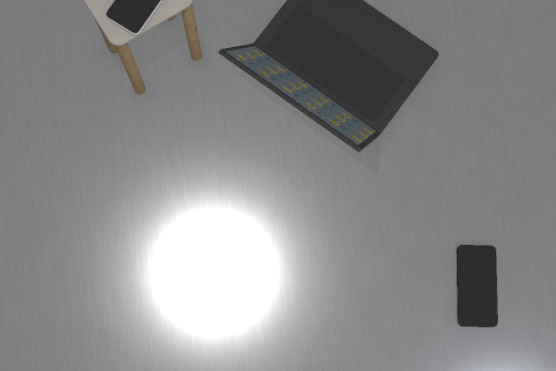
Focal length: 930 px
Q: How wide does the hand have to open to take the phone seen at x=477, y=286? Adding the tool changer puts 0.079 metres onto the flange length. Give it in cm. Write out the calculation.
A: Distance: about 176.8 cm
Endpoints: (457, 286), (496, 286)
Size in the image = 496 - 457 = 39 px
Real size = distance * size in the image / focal length = 176.8 * 39 / 930 = 7.4 cm
